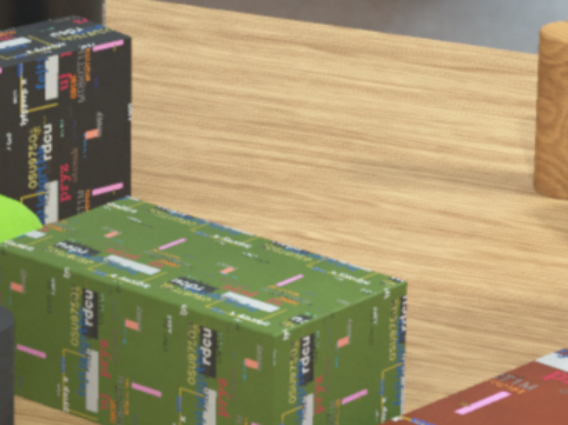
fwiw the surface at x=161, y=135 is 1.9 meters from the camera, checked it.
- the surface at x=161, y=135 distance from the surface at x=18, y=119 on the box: 0.14 meters
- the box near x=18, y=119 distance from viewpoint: 1.77 meters
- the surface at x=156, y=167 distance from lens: 1.86 meters
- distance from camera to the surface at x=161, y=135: 1.9 meters
